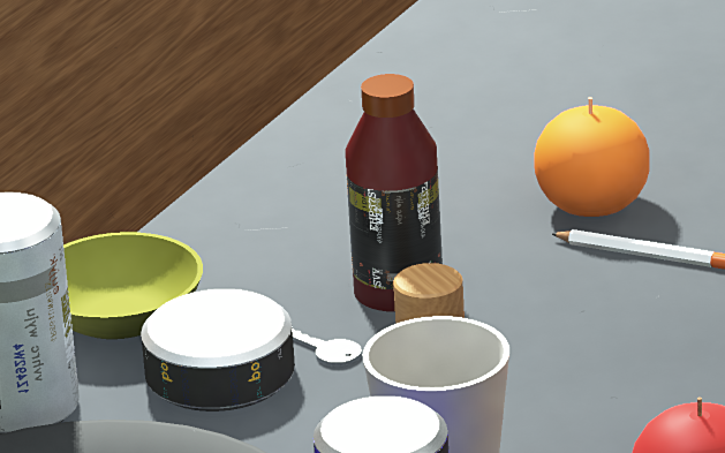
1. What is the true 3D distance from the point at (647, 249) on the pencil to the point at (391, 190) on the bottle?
0.17 metres
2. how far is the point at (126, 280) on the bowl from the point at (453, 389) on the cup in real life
0.35 metres
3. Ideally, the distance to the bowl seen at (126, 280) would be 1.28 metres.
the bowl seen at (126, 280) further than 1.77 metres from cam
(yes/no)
yes
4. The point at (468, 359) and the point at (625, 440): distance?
0.11 metres
